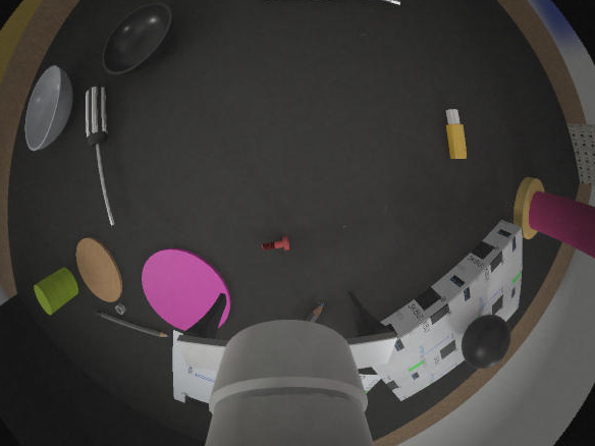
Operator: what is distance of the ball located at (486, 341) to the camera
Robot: 0.14 m
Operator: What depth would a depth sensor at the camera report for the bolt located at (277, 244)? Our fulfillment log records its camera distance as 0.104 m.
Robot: 0.104 m
